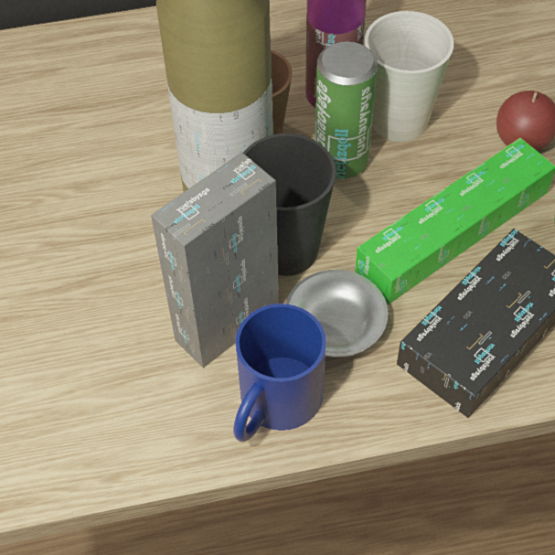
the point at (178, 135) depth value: 89 centimetres
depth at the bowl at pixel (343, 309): 90 centimetres
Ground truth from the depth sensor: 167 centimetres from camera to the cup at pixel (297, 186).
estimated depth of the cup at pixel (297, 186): 167 centimetres
